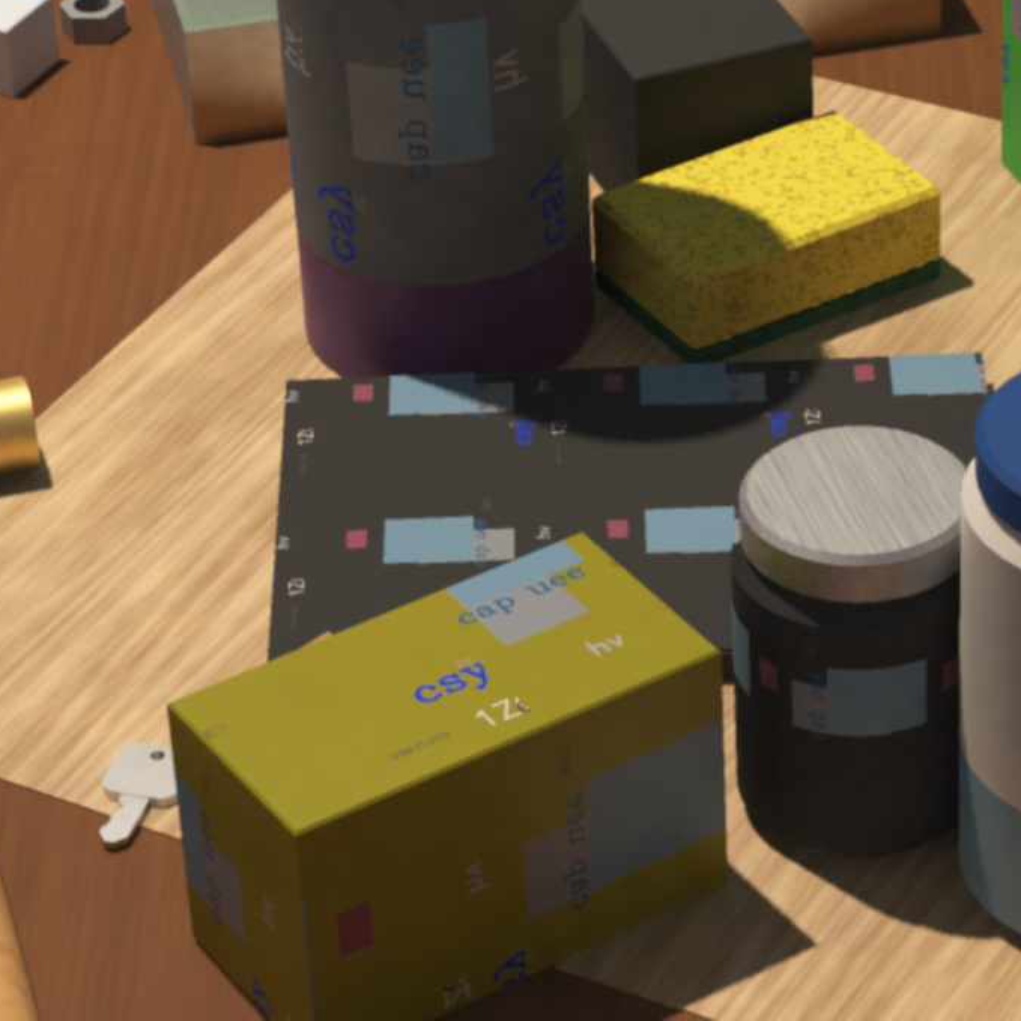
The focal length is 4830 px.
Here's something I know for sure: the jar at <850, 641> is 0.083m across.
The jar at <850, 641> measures 0.083m across.
